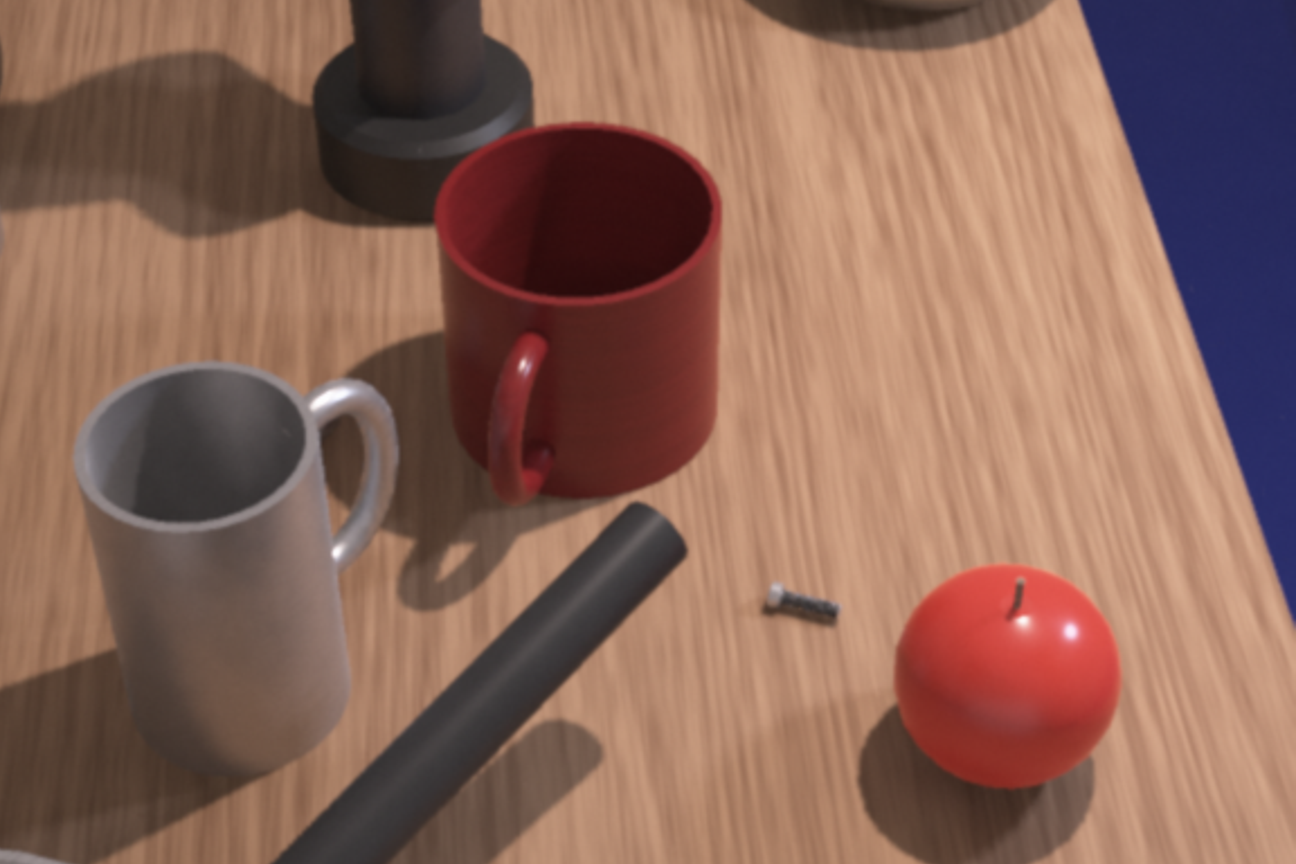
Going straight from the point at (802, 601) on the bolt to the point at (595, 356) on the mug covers 10 centimetres.
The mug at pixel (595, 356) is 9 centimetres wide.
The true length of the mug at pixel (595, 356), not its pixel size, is 13 centimetres.
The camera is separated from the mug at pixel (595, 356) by 81 centimetres.
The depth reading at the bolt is 82 centimetres.
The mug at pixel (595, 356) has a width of 9 centimetres.
